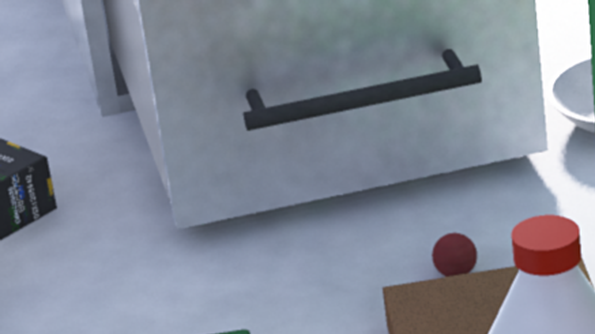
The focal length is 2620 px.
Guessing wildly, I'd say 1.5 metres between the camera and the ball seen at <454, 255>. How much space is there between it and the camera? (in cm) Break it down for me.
Actual size ≈ 2.5 cm
Endpoints: (432, 257), (476, 250)
Apparent size = sqrt((476 - 432)^2 + (257 - 250)^2) = 45 px
Distance from the camera = focal length * actual size / apparent size = 2620 * 2.5 / 45 = 145.6 cm
